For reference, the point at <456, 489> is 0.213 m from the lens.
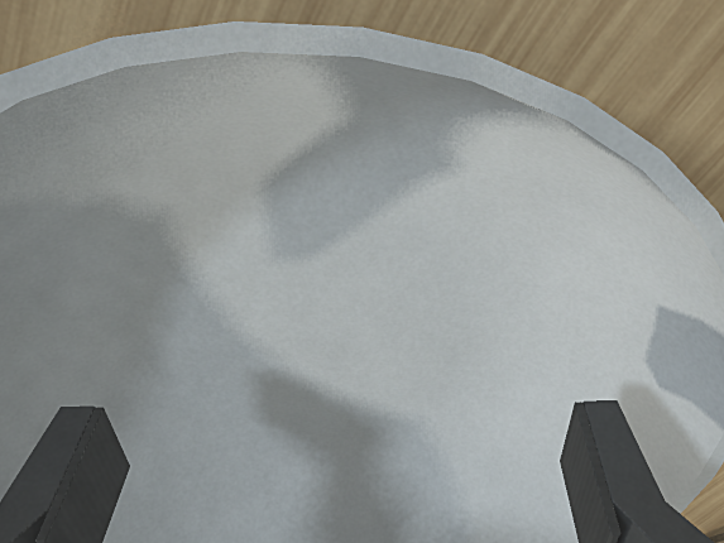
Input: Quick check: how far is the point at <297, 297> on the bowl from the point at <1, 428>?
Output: 0.083 m
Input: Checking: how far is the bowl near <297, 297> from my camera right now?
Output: That's 0.178 m.
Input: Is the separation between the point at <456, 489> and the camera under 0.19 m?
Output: No.
